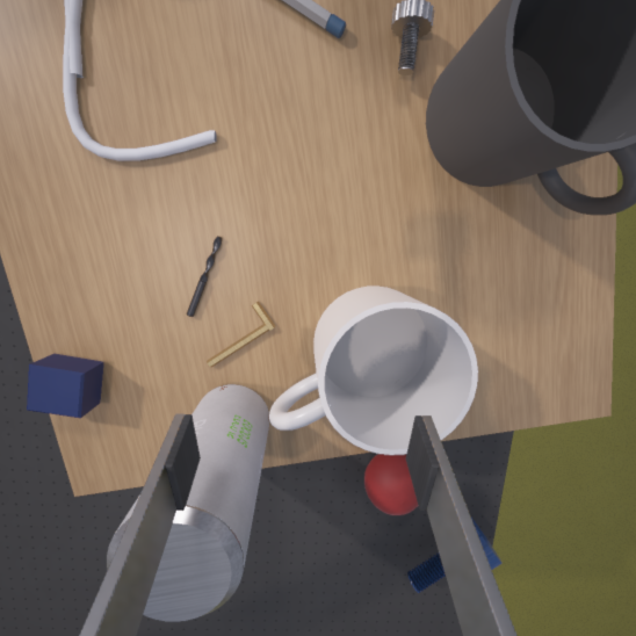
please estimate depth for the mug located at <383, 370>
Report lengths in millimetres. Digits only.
267
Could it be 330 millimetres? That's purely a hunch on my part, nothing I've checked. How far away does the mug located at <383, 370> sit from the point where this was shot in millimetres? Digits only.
267
